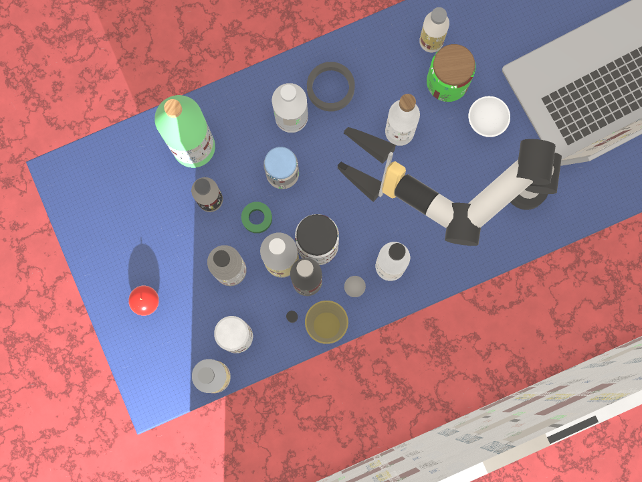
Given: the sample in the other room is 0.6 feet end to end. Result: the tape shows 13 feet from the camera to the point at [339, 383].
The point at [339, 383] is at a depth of 13 feet.
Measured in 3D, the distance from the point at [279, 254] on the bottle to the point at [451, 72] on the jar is 2.2 feet.
